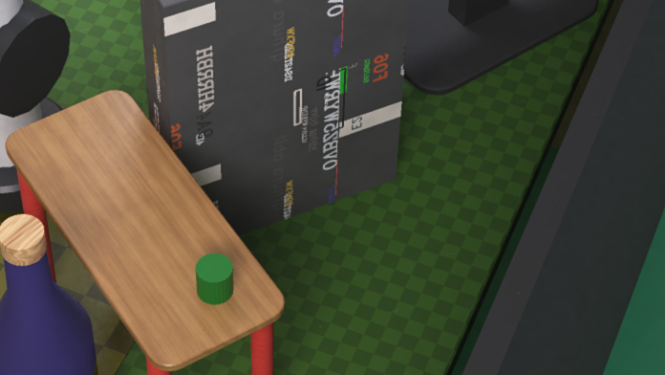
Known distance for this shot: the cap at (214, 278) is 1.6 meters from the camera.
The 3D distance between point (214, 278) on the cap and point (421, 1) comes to 0.67 meters.
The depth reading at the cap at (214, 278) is 1.6 meters.
